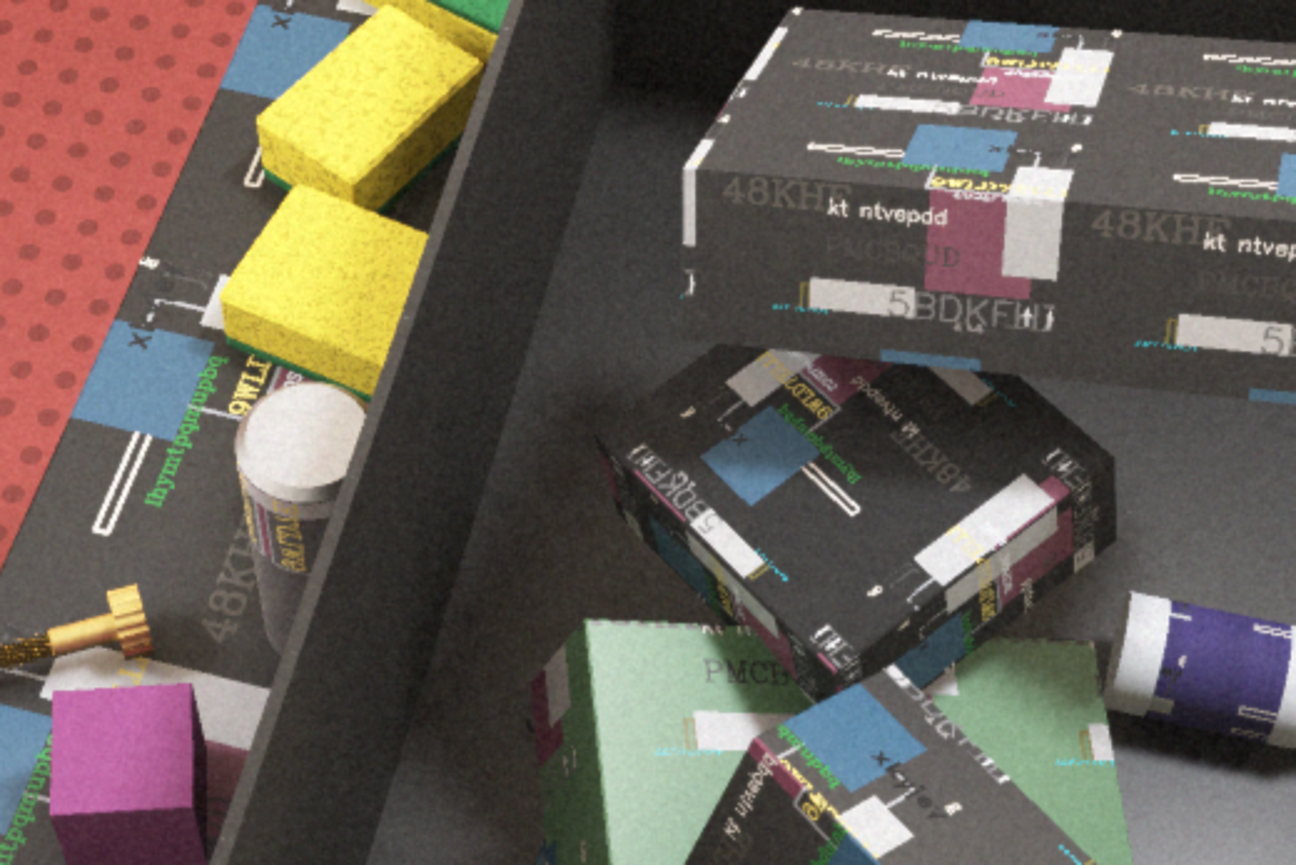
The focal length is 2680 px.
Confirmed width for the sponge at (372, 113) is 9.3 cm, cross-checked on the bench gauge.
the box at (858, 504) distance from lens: 88.4 cm
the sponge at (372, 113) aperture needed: 9.3 cm
